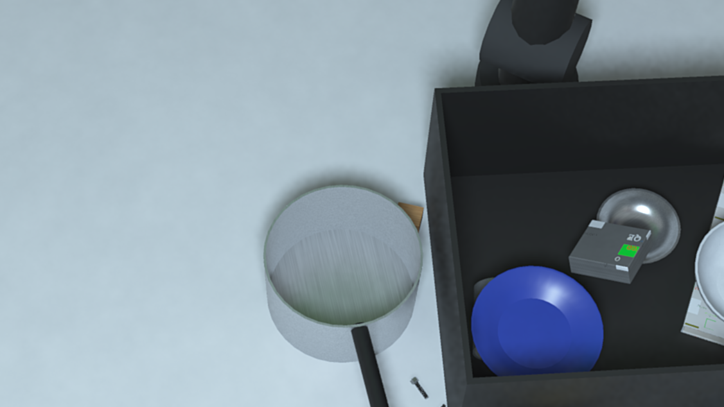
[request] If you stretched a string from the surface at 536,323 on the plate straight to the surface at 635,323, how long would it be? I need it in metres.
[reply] 0.16 m
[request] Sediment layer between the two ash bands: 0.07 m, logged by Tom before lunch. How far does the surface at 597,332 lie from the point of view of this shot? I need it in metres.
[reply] 2.2 m
